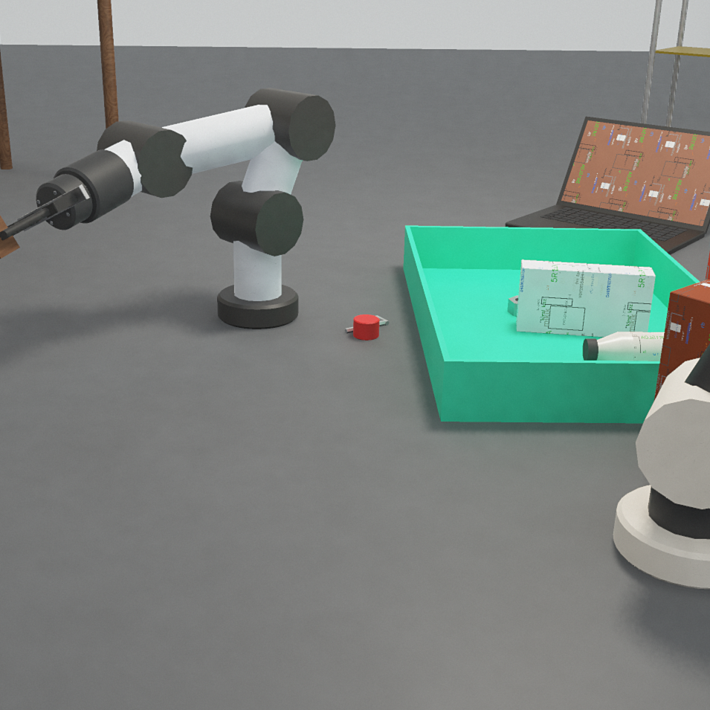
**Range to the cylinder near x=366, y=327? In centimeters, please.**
138.1 centimetres

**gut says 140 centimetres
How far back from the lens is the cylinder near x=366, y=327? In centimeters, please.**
138.1 centimetres

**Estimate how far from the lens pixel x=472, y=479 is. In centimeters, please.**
102.7 centimetres

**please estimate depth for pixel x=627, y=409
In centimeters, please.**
115.5 centimetres

